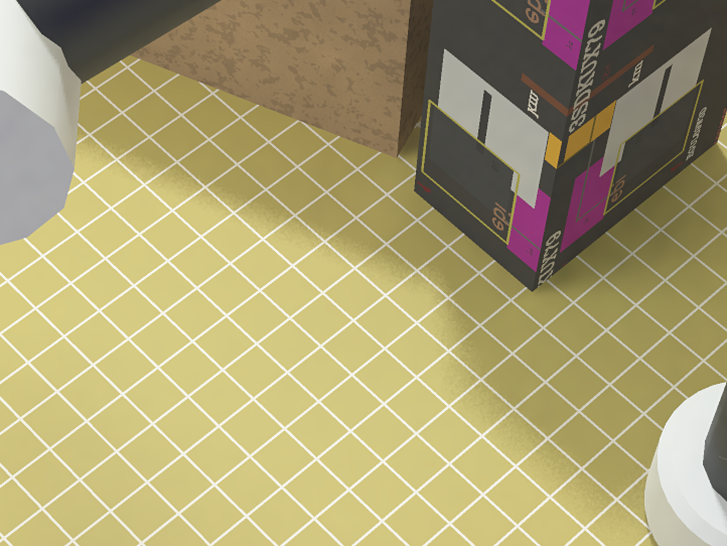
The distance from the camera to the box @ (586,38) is 60.8 cm.
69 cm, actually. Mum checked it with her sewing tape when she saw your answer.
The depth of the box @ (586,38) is 69 cm.
